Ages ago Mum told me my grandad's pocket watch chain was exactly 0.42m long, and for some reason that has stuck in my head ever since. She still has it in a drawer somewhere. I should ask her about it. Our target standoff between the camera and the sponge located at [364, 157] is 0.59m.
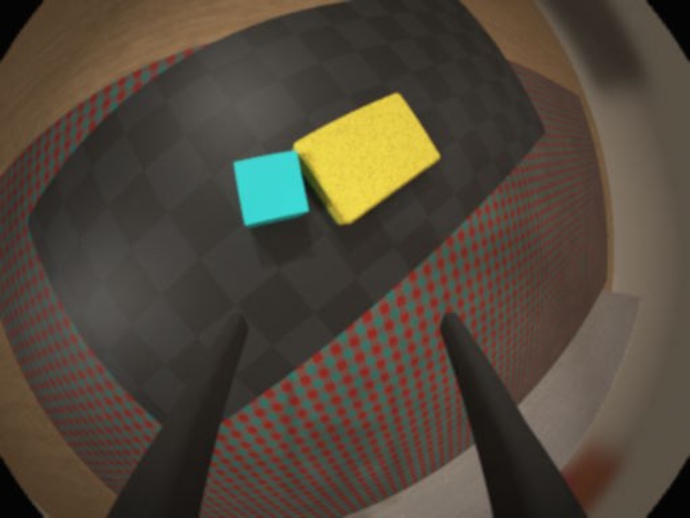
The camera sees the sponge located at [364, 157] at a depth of 0.166m.
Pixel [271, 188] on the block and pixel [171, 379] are 0.183m apart.
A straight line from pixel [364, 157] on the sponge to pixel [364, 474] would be 0.358m long.
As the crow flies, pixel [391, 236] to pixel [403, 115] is 0.105m.
